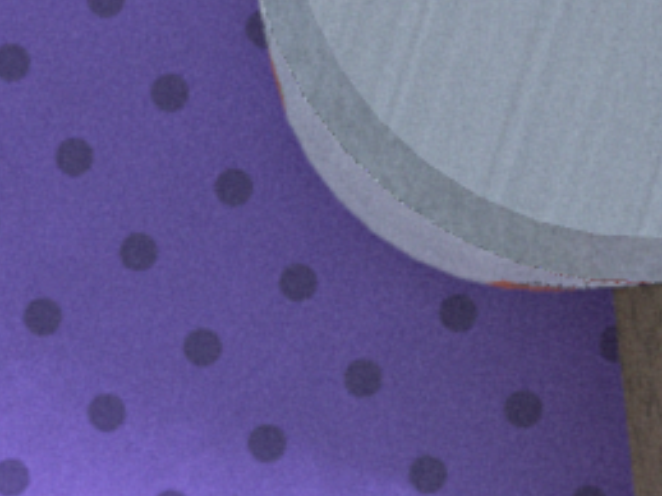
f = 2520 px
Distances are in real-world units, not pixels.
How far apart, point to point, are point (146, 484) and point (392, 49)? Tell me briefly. Going straight from point (146, 484) to point (392, 49) covers 123 mm.
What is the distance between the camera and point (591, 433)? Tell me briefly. The camera is separated from point (591, 433) by 340 mm.
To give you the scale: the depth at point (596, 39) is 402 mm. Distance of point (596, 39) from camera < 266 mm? no
